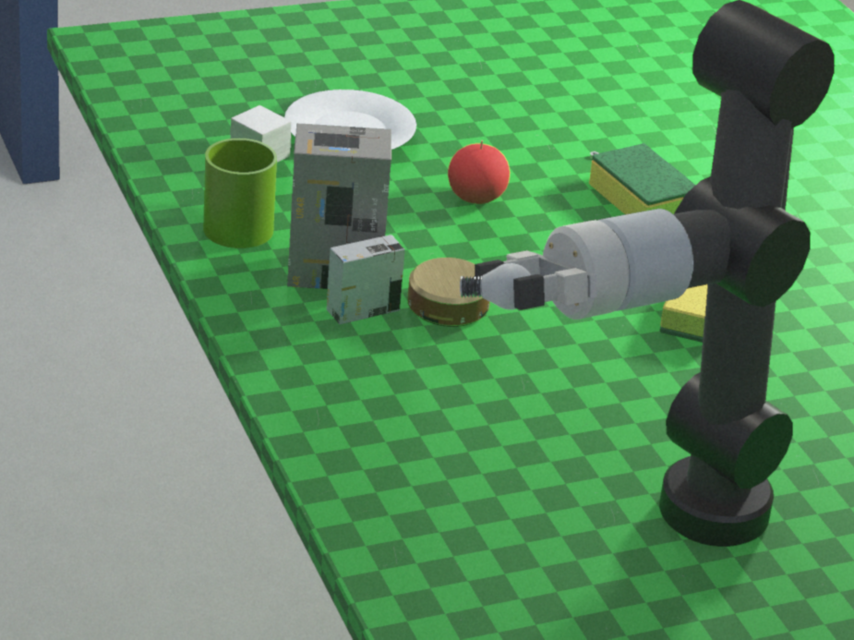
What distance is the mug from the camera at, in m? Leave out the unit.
2.47
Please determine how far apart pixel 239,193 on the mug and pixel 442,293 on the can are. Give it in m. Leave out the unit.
0.25
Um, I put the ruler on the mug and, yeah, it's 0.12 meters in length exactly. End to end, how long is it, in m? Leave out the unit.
0.12
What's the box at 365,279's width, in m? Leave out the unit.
0.08
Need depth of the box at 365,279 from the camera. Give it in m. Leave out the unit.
2.43
